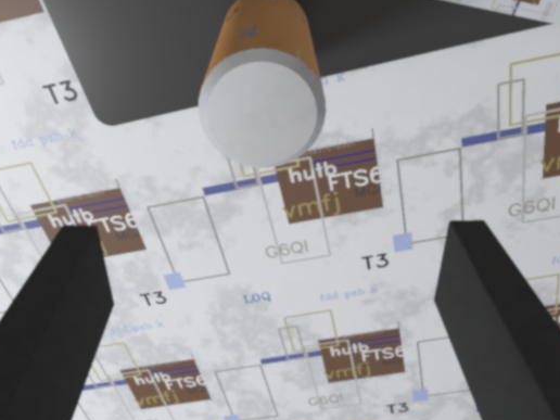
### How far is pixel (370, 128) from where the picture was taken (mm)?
approx. 363 millimetres

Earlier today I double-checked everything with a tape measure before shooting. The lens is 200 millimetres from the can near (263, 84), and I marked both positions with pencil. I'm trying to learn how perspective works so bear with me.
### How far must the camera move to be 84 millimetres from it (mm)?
116 millimetres

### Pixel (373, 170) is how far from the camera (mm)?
approx. 376 millimetres

